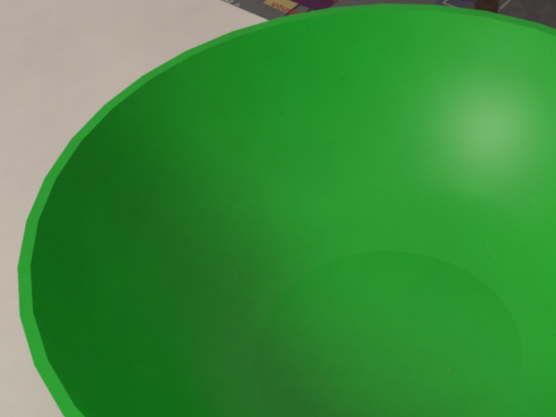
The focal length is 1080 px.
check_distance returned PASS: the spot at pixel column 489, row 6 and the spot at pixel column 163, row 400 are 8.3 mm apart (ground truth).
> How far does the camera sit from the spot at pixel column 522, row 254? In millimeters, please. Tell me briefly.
305 mm, roughly.
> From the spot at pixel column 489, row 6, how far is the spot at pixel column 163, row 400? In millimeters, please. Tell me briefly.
It looks closer to 1048 mm, so I'd double-check that 8.3 mm.
